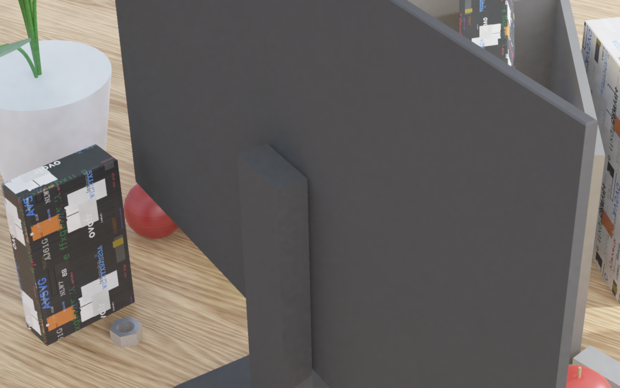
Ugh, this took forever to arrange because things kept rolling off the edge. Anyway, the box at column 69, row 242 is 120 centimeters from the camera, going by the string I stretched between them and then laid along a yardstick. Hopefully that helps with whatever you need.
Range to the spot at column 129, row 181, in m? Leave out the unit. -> 1.464
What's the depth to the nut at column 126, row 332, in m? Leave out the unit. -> 1.23
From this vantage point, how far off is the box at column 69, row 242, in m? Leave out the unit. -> 1.2
